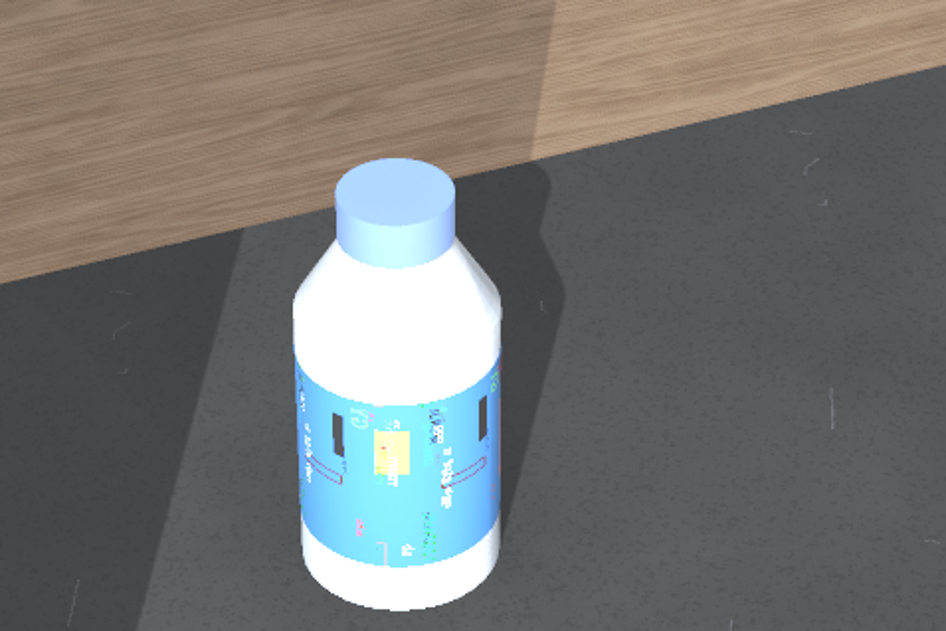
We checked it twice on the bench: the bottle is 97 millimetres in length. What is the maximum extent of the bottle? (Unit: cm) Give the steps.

Real size ≈ 9.7 cm, as given
Answer: 9.7 cm
